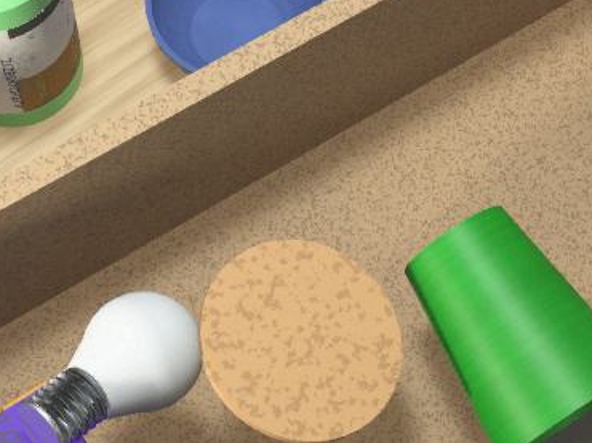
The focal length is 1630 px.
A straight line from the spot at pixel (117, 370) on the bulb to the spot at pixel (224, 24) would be 0.25 m long.
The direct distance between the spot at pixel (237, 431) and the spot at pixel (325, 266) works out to 0.11 m.
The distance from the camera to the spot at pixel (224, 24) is 0.83 m.
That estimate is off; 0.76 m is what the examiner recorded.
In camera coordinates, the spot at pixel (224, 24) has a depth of 0.76 m.
